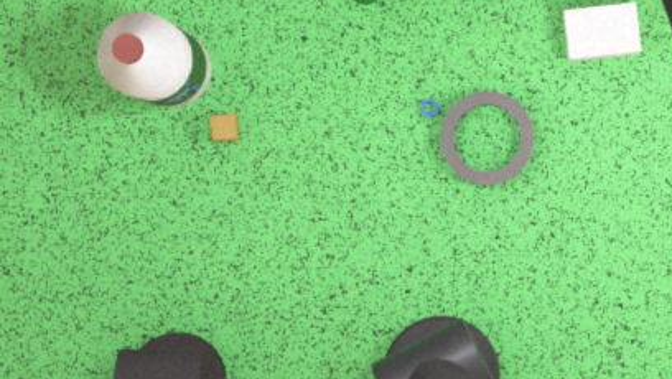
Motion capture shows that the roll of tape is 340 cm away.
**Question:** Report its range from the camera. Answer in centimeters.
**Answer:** 340

